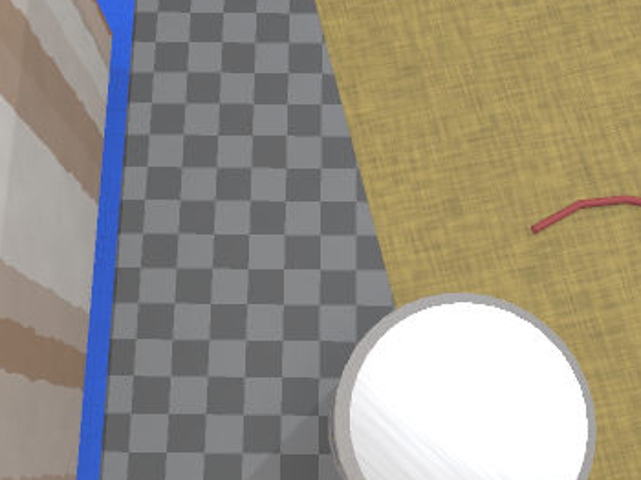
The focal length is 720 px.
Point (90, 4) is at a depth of 103.8 cm.
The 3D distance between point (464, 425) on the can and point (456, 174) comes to 16.3 cm.
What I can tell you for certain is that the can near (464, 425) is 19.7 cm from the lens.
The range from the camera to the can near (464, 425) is 19.7 cm.
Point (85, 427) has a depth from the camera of 97.6 cm.
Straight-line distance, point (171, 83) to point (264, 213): 7.9 cm.
